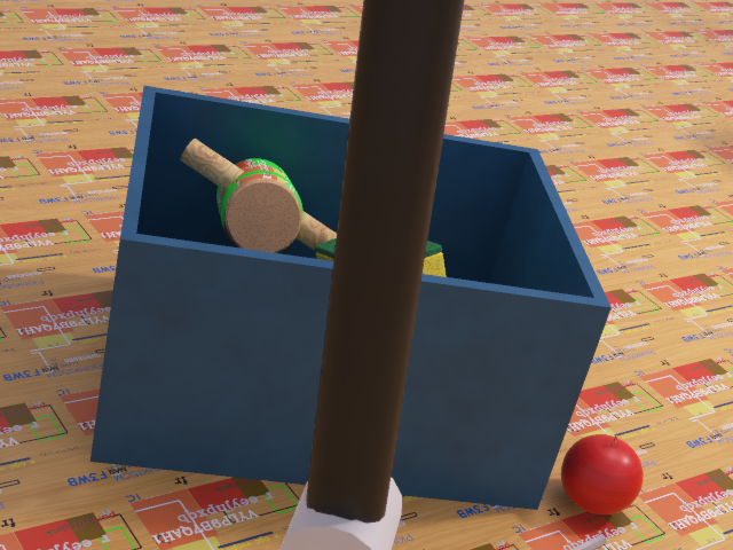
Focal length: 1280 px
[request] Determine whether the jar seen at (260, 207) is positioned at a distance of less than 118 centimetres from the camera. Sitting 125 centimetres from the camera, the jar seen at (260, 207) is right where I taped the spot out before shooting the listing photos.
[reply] Nope.
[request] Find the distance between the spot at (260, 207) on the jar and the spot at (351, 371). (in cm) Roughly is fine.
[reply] 51 centimetres.
